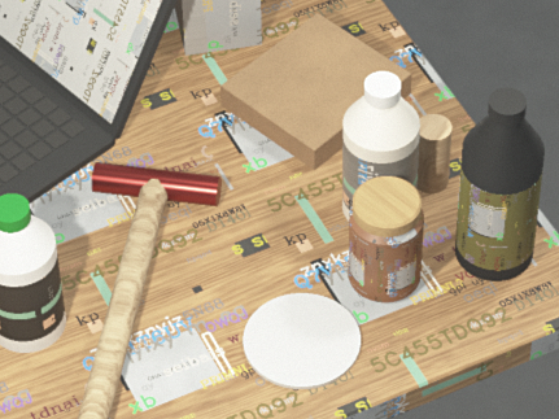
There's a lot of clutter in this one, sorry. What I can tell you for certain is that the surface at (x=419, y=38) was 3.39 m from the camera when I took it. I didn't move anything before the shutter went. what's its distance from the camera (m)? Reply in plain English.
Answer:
The depth is 3.39 m.
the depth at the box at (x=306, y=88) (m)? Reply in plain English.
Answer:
2 m.
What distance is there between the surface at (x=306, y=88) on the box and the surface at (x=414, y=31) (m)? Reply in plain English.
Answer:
1.42 m
